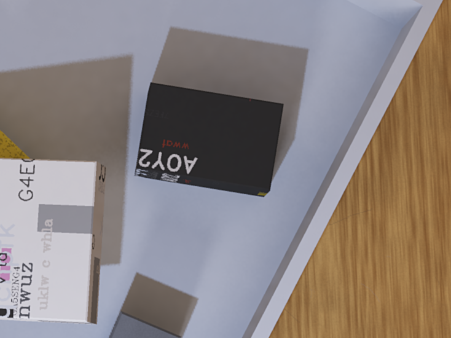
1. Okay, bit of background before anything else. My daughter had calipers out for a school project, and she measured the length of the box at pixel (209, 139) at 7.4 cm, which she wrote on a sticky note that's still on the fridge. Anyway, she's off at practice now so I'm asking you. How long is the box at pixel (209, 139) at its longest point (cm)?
7.4 cm, going by the figure you gave.
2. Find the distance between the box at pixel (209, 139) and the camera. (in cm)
The camera is 115.2 cm from the box at pixel (209, 139).
